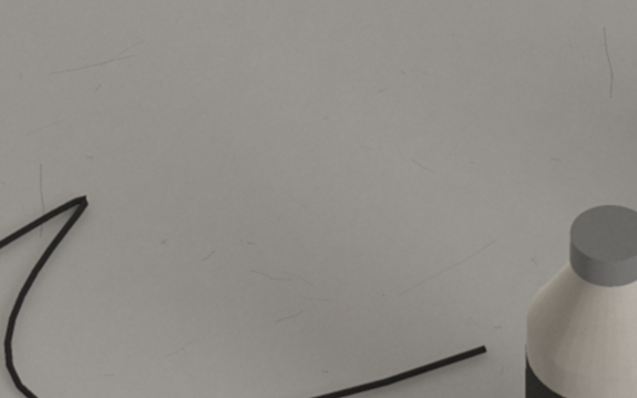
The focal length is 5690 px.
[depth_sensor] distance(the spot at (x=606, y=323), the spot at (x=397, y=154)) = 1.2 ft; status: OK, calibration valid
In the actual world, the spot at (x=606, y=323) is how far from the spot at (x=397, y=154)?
1.2 ft

